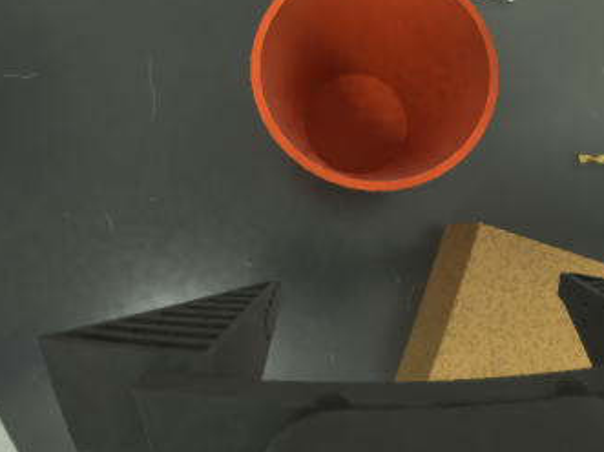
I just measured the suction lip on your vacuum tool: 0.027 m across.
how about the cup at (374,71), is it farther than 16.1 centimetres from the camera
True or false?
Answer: true
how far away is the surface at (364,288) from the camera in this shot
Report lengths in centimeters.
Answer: approximately 25.7 centimetres
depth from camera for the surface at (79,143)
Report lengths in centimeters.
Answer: approximately 26.2 centimetres
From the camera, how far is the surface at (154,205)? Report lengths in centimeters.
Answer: approximately 26 centimetres
